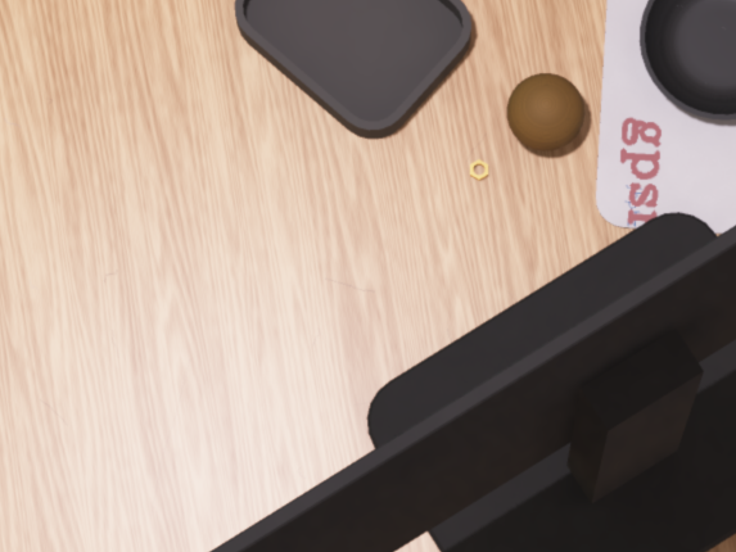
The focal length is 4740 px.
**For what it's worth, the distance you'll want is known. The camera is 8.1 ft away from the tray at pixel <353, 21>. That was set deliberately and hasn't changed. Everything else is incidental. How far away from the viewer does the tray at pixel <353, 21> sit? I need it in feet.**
The camera is 8.1 ft from the tray at pixel <353, 21>.

